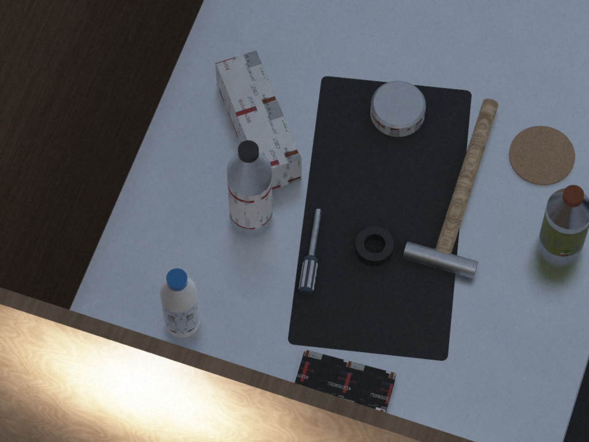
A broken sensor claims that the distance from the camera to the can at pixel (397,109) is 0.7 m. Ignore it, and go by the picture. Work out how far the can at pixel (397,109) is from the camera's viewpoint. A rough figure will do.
about 3.2 m
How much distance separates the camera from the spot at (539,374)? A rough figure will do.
about 3 m
